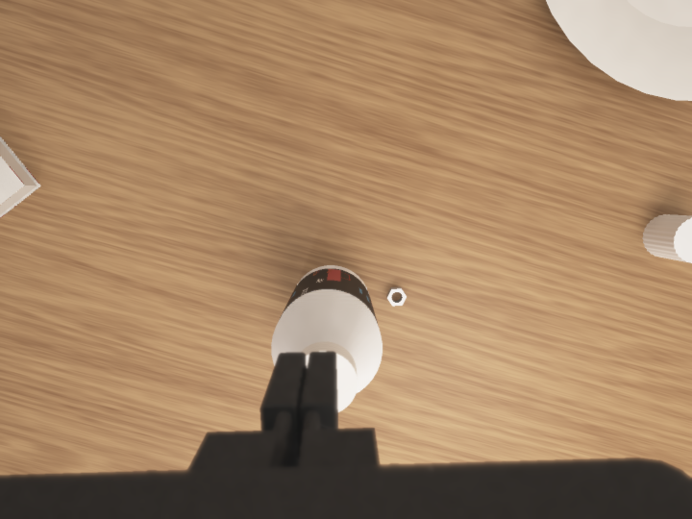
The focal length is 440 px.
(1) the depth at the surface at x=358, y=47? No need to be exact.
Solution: 31cm
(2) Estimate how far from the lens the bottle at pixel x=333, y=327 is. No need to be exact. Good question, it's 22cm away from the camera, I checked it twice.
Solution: 22cm
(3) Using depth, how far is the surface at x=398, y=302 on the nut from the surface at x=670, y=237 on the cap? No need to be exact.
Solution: 19cm
